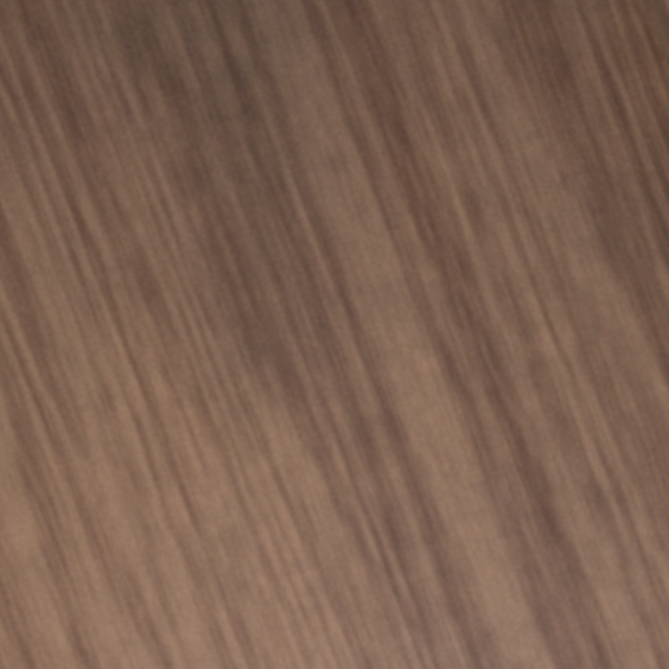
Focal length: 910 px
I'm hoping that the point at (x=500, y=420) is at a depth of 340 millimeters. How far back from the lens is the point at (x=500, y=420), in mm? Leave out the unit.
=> 176
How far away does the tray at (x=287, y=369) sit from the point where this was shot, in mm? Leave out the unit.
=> 177
